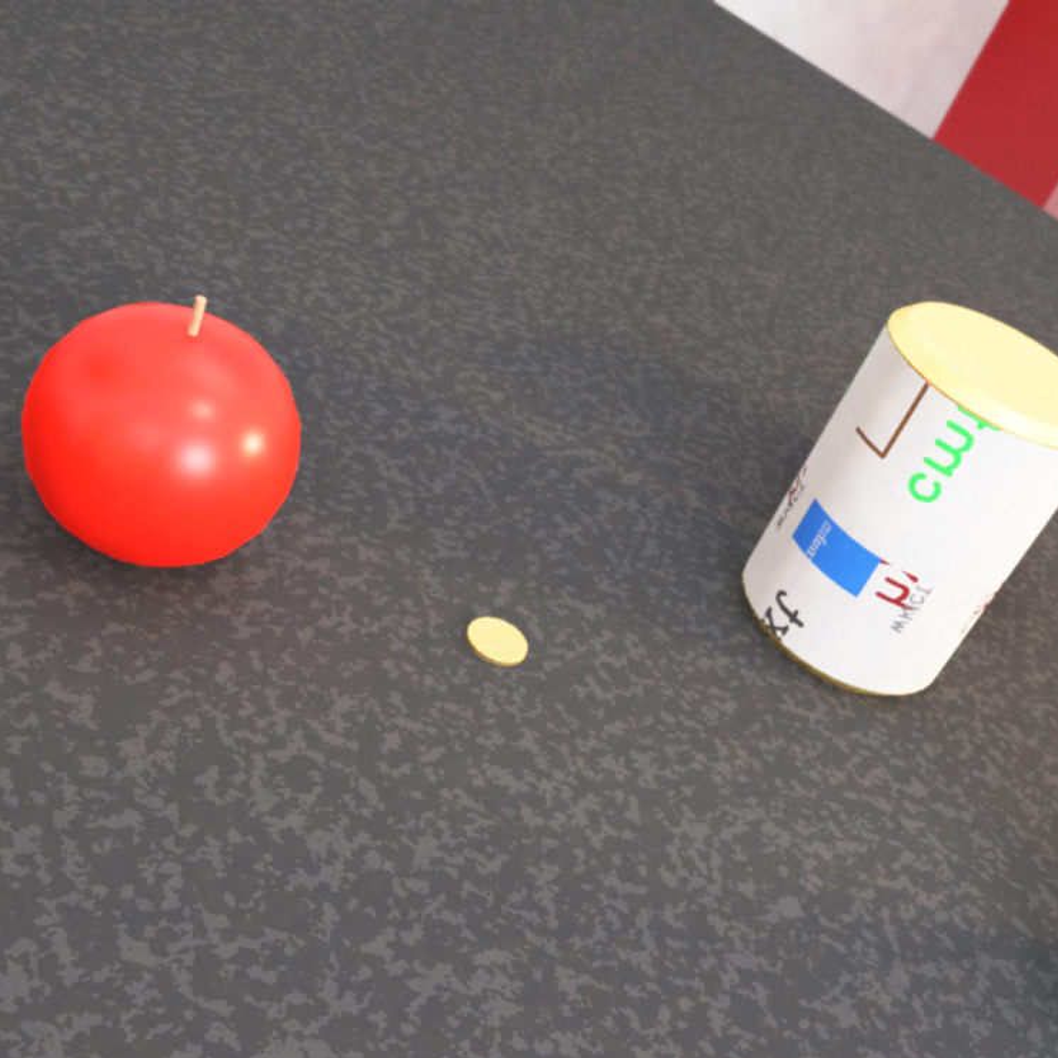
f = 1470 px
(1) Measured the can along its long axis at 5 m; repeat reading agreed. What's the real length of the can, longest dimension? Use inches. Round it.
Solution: Roughly 5 in. The 5 m figure must have the wrong number or unit.
